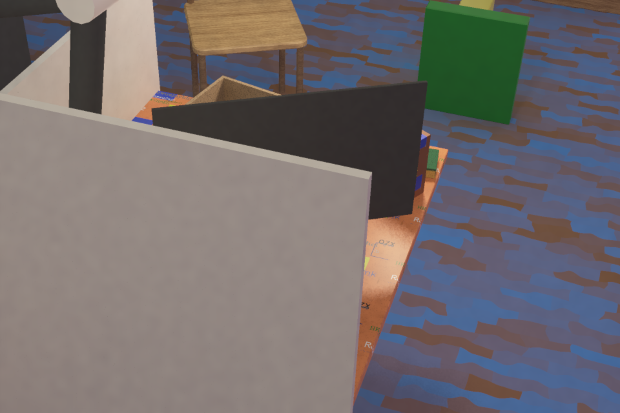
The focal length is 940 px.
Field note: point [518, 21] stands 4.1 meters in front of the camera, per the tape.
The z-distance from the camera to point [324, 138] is 2.17 meters.
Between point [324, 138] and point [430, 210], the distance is 1.79 meters.
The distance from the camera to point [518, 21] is 4.1 meters.
